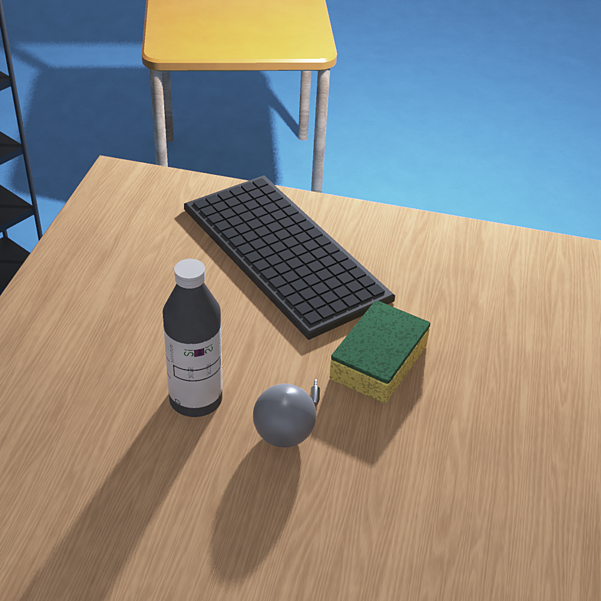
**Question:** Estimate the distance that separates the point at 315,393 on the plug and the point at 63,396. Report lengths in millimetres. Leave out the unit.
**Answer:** 278

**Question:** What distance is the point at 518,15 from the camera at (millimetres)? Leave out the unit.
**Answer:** 3417

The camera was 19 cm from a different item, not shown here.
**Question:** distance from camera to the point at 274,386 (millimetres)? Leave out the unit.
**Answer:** 1014

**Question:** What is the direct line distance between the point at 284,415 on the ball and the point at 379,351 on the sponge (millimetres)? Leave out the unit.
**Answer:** 159

